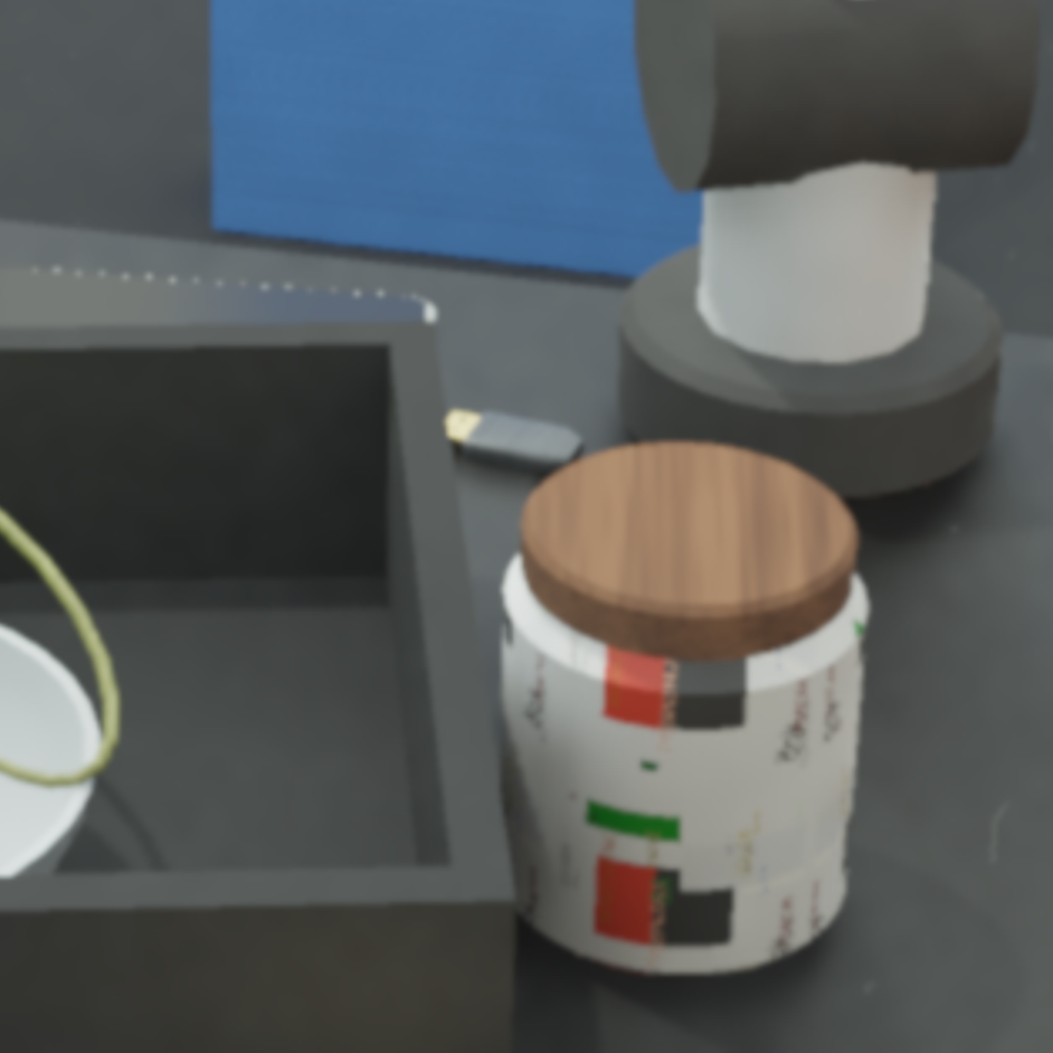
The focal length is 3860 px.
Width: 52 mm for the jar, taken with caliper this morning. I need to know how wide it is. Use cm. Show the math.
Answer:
Real size: about 5.2 cm (as stated)
No estimate is needed, so the answer is 5.2 cm.
